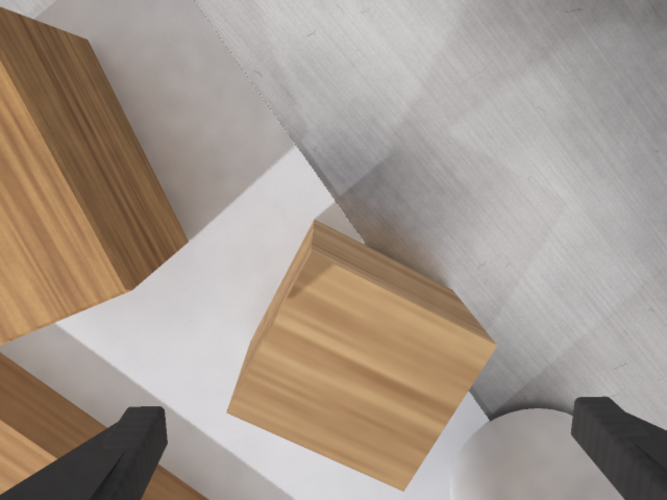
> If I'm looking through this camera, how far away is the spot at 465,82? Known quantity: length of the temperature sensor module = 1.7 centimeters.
16.2 centimeters.
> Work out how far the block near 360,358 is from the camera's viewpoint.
13.1 centimeters.
